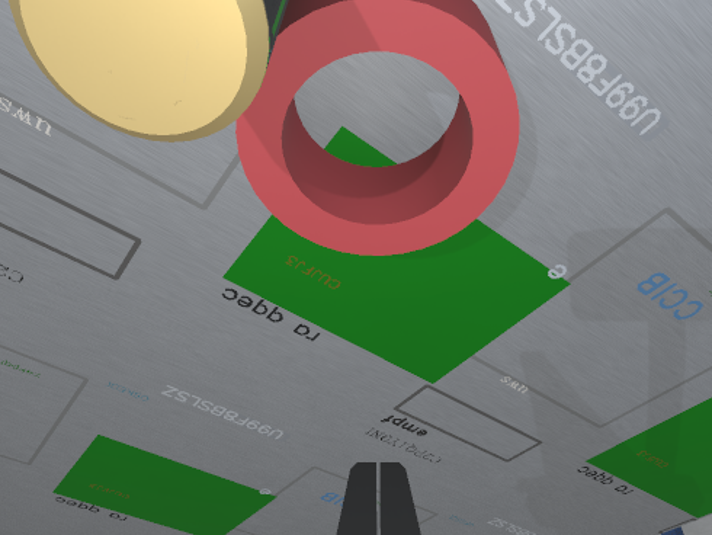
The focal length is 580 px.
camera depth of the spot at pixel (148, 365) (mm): 404
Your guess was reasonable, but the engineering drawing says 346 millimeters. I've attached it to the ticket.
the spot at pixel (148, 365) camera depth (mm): 346
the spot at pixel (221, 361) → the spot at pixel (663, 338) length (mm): 252
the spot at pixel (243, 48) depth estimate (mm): 106
